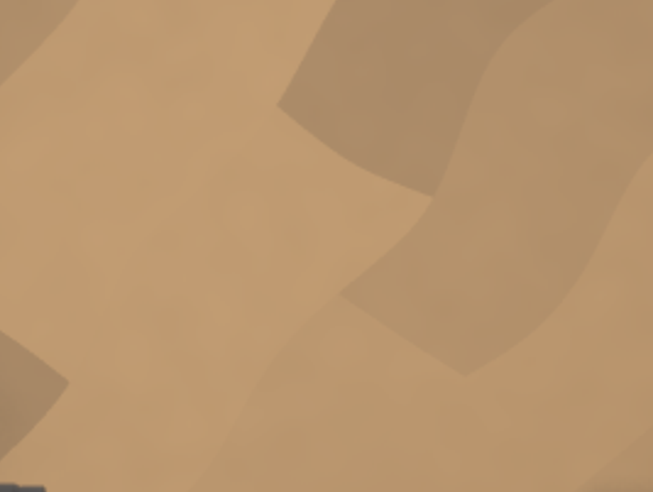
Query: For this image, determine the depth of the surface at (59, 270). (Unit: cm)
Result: 15 cm
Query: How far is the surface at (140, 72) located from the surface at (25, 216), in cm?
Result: 3 cm
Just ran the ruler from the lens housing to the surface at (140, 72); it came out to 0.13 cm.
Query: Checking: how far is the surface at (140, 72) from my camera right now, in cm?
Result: That 0.13 cm doesn't fit this picture. I'd estimate 14 cm.
